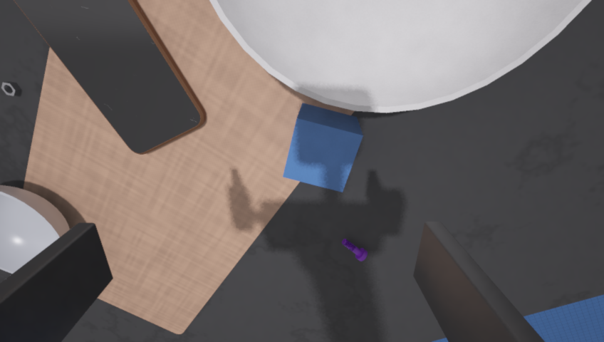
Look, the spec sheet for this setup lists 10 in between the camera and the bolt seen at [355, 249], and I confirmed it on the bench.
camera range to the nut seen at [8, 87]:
8.6 in
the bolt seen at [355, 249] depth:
10 in
